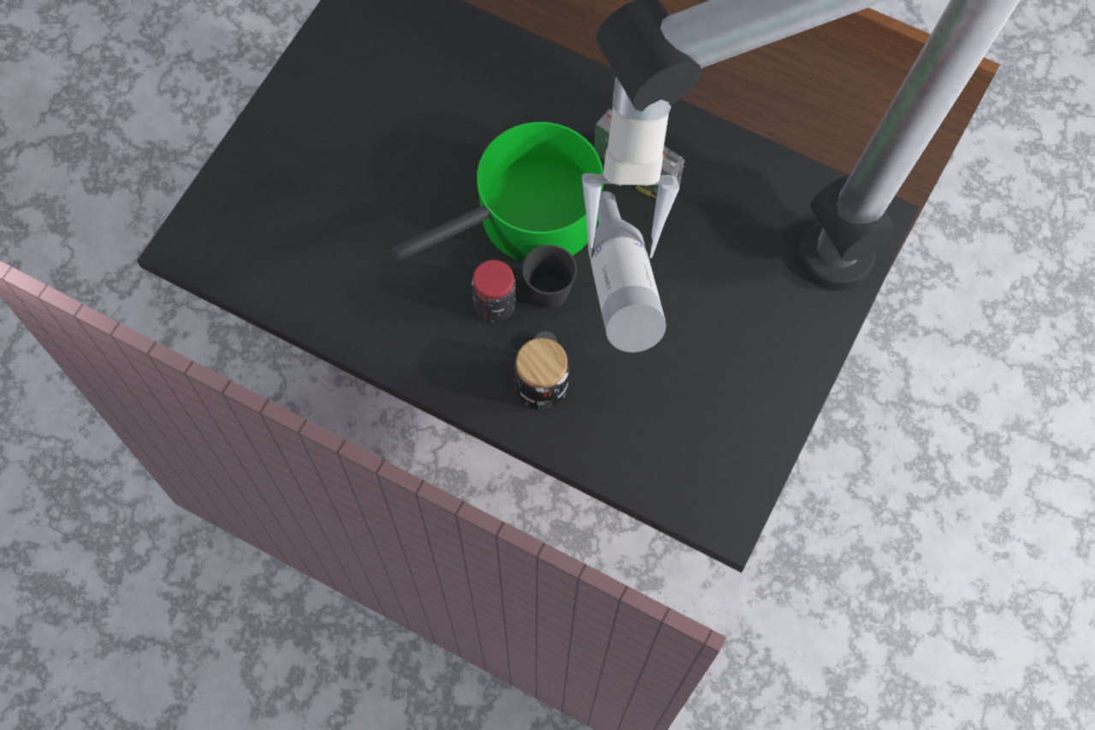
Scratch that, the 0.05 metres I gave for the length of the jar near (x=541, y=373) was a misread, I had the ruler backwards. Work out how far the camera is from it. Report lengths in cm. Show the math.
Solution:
Physical size ≈ 11.3 cm
Endpoints: (541, 338), (541, 409)
Apparent size = 409 - 338 = 71 px
Focal length ≈ 1430 px
Depth = focal length · physical size / apparent size = 1430 · 11.3 / 71 = 227.6 cm
